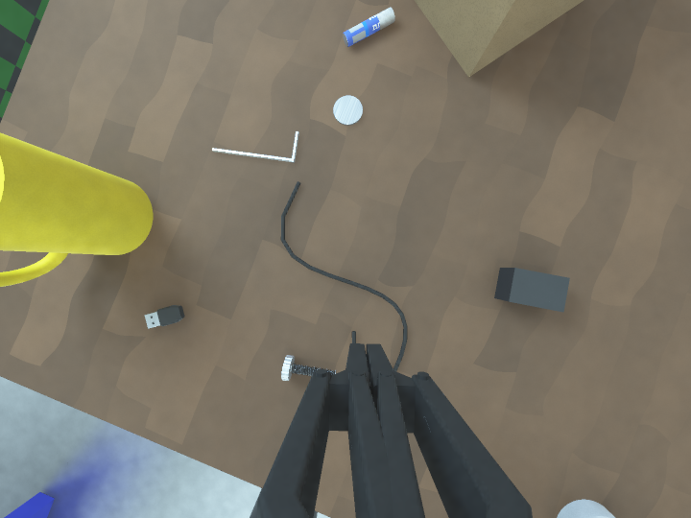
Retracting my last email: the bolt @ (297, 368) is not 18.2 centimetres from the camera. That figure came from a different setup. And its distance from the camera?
Approx. 22.2 centimetres

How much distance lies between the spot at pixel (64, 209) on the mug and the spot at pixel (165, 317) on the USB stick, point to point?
Approx. 10.2 centimetres

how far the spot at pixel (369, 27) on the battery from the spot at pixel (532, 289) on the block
Approx. 24.5 centimetres

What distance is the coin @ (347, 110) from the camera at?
Approx. 23.5 centimetres

